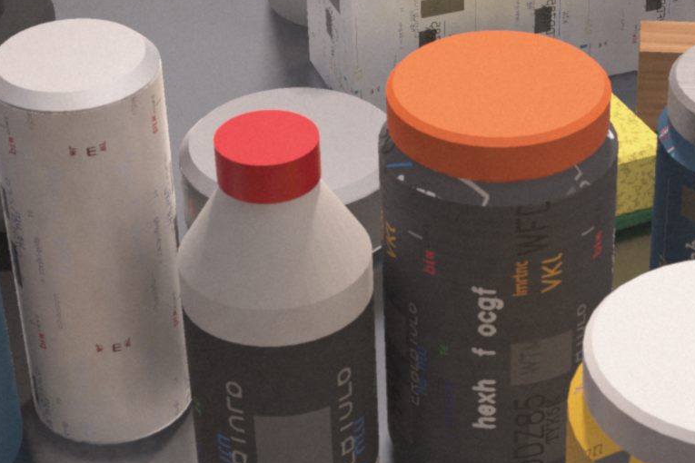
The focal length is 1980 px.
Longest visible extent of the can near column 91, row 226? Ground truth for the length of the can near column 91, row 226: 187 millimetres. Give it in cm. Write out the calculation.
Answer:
Actual span = 18.7 cm (as stated)
There's nothing to calculate: the length is 18.7 cm.
